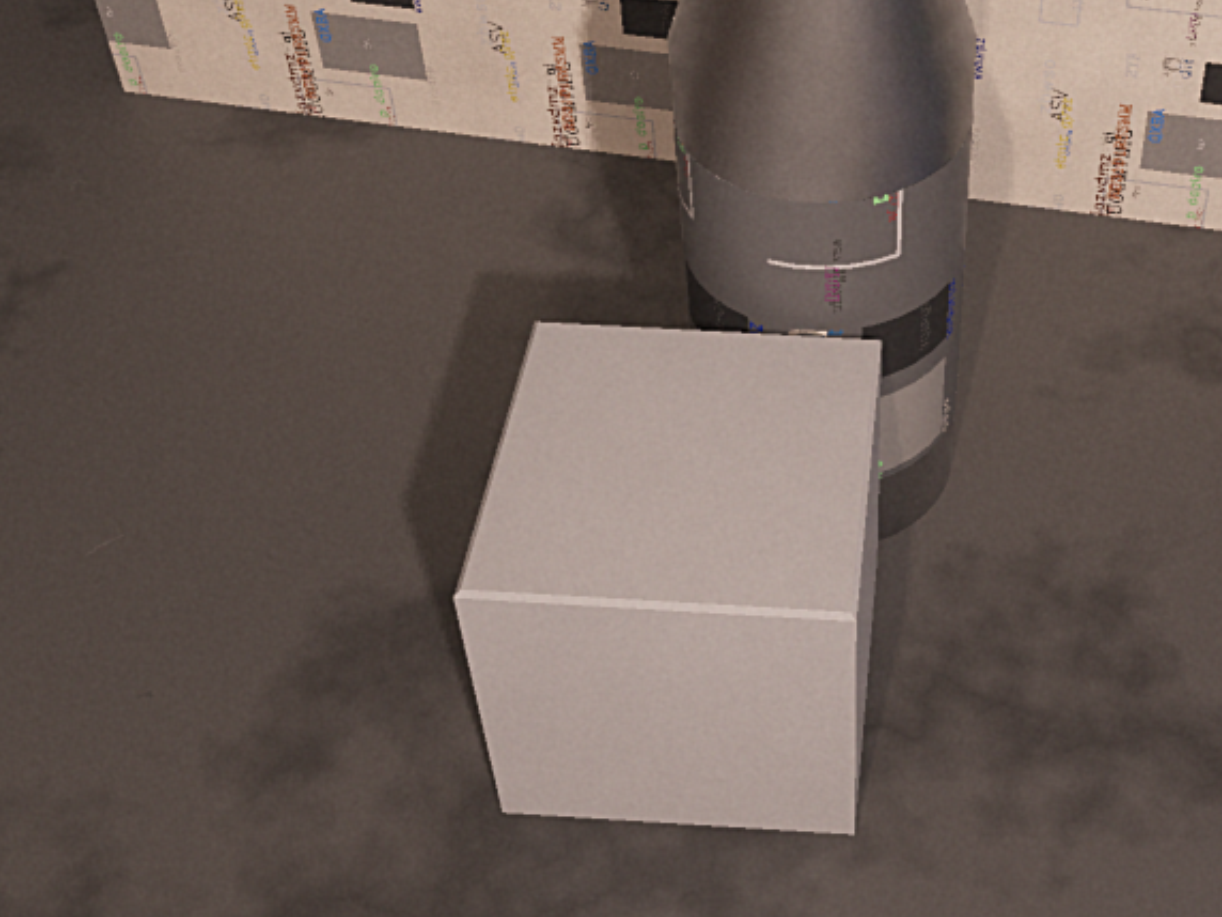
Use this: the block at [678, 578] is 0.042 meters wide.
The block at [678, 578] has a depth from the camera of 0.189 meters.
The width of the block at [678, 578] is 0.042 meters.
